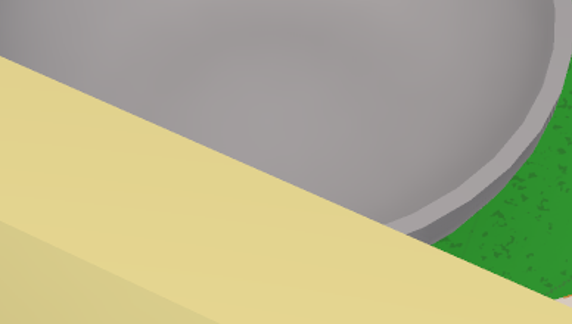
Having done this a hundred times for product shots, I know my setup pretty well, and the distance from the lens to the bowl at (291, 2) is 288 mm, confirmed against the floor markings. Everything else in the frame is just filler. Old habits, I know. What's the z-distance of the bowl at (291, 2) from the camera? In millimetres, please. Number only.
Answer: 288
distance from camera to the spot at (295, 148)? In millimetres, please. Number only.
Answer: 273
